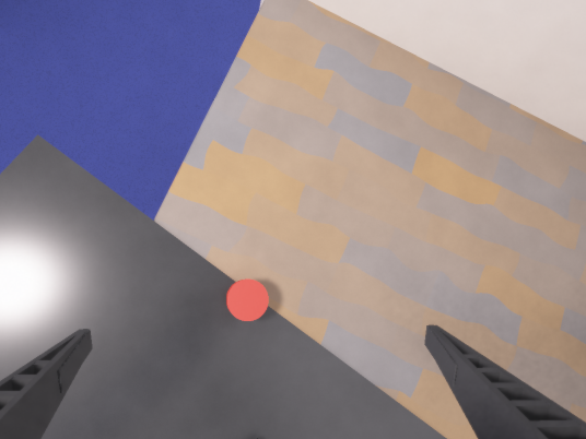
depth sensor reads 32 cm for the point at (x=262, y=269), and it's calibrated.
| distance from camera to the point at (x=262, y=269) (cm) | 32 |
